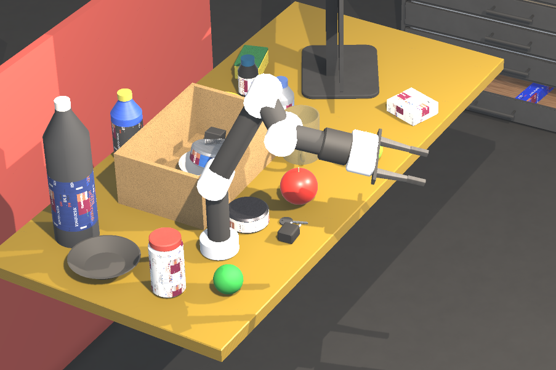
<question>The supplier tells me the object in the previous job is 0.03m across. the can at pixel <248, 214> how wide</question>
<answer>0.08m.</answer>
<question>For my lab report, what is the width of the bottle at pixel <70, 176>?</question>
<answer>0.09m.</answer>
